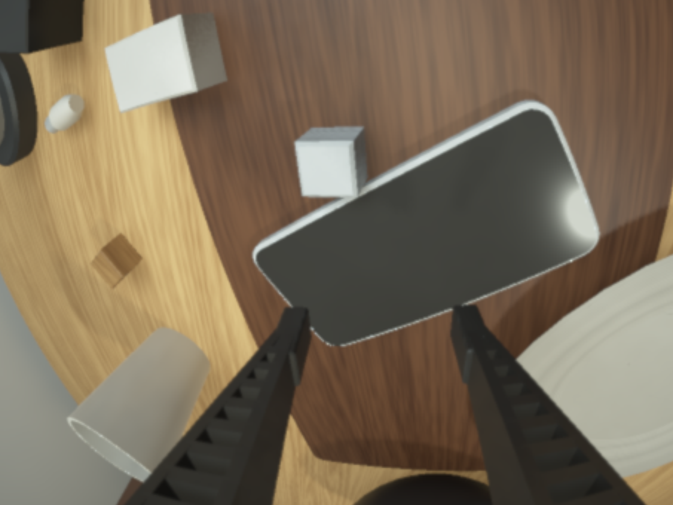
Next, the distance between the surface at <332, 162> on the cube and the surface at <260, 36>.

63 millimeters

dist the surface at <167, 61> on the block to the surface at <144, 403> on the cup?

197 millimeters

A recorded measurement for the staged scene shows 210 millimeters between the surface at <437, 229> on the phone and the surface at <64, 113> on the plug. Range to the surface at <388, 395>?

246 millimeters

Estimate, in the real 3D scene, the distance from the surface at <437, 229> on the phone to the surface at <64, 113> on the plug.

210 millimeters

